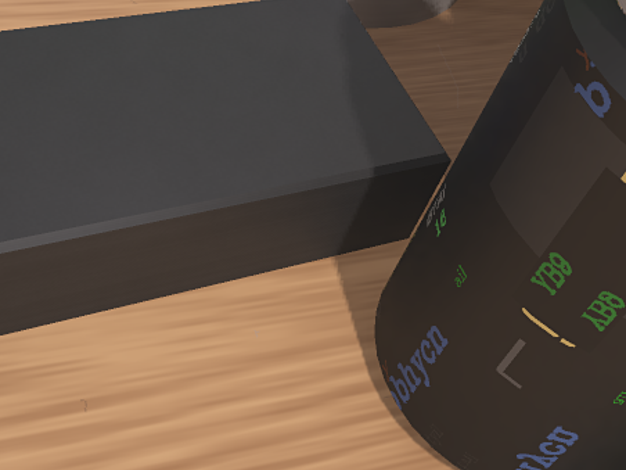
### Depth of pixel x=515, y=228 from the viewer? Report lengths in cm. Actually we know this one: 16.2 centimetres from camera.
The depth is 16.2 centimetres.

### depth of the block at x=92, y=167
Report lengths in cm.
That's 19.1 centimetres.

